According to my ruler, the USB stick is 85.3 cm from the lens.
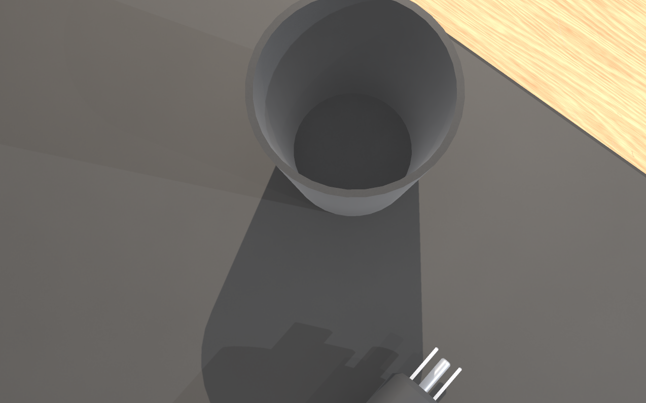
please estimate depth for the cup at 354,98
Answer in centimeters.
65 cm
